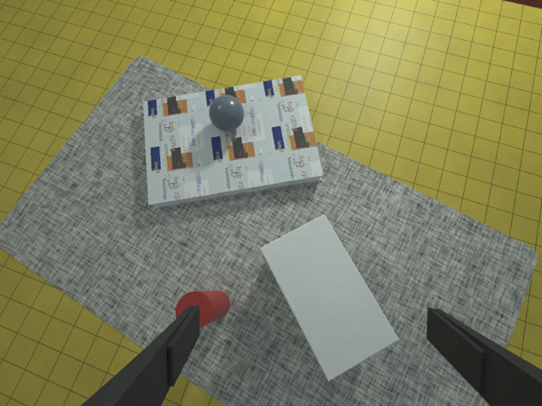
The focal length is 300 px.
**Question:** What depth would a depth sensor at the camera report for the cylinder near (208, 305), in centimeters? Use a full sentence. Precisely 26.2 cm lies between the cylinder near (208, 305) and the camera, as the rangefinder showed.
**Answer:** The range from the camera to the cylinder near (208, 305) is 26.2 cm.

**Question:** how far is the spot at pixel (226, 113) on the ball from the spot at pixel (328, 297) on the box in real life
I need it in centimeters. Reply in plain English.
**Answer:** Straight-line distance, the spot at pixel (328, 297) on the box to the spot at pixel (226, 113) on the ball: 23.3 cm.

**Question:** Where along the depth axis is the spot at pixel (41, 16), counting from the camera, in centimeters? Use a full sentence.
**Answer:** The z-distance from the camera to the spot at pixel (41, 16) is 48.3 cm.

